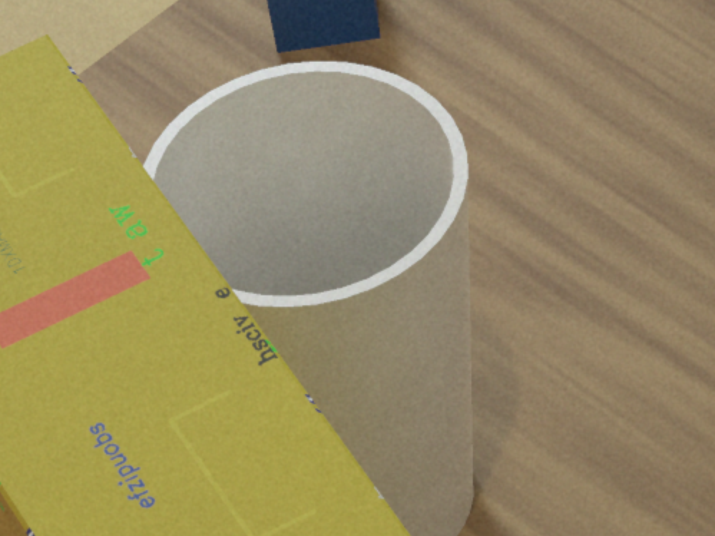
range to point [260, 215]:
118.5 cm
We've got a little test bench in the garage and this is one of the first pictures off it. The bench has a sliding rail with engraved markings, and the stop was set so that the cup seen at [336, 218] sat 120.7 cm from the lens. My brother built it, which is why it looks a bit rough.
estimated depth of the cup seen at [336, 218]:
120.7 cm
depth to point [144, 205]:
100.1 cm
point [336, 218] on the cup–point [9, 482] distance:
25.9 cm
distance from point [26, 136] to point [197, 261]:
5 cm
